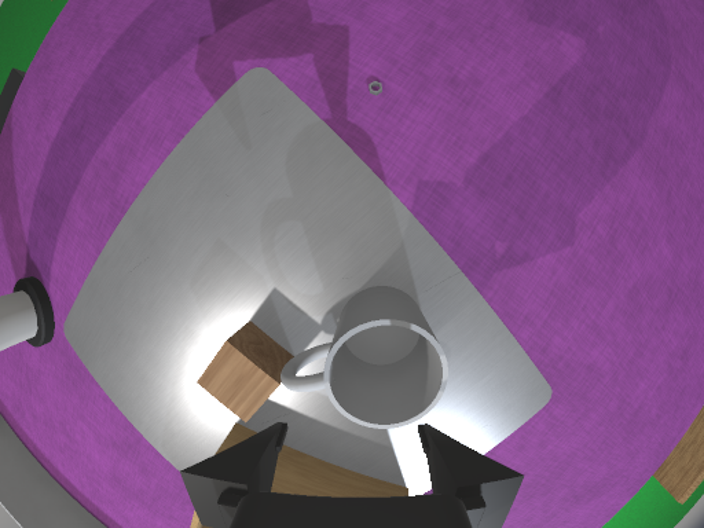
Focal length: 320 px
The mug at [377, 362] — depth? About 25 cm
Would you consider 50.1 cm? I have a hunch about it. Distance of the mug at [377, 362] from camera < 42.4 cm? Yes
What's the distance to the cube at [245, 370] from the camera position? About 21 cm
